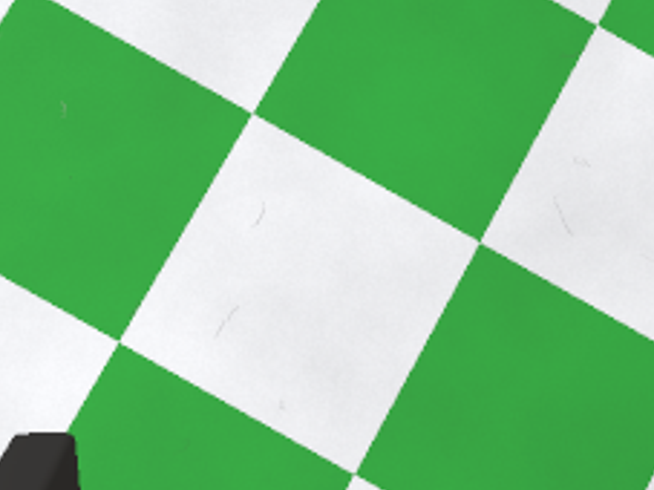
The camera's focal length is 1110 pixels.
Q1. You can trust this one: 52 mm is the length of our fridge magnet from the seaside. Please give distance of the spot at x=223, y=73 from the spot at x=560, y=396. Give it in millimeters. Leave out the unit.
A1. 104

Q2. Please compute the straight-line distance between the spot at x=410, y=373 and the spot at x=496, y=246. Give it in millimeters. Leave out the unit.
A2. 35

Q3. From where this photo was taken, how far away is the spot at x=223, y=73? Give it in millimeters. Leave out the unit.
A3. 249

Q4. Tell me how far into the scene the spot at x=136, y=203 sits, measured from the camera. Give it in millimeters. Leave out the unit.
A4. 244

